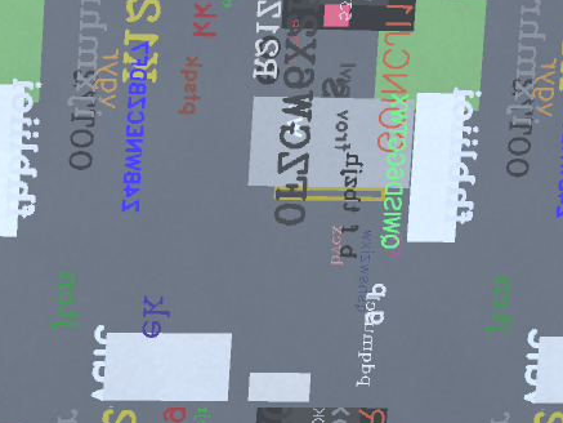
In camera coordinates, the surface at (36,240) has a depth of 68 cm.
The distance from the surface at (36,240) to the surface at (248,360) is 3 cm.
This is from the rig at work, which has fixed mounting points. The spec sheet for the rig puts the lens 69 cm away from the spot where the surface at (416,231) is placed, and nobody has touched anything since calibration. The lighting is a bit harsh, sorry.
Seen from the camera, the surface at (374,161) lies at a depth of 69 cm.
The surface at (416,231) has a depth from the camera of 69 cm.
